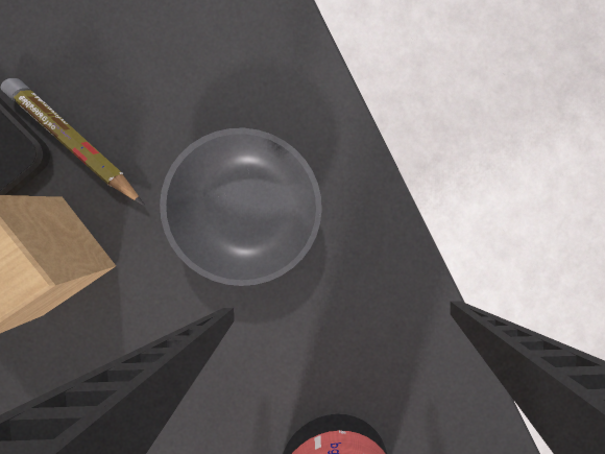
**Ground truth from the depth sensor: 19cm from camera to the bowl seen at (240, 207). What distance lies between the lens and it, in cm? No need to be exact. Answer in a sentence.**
The distance from the camera to the bowl seen at (240, 207) is 19cm.

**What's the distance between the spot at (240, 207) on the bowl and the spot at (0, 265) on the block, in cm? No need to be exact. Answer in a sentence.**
In the real scene, the spot at (240, 207) on the bowl and the spot at (0, 265) on the block are separated by 10cm, point to point.

